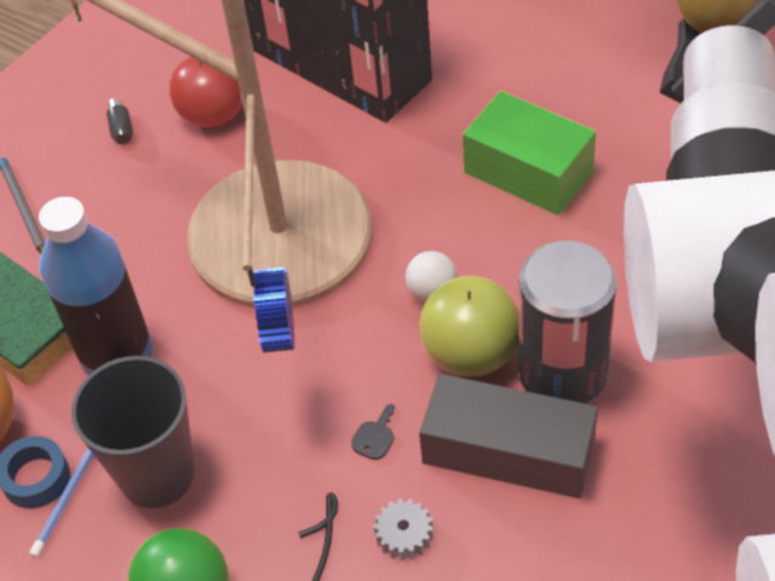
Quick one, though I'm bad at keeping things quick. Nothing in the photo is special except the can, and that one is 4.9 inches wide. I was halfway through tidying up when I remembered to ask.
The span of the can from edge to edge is 4.9 inches.
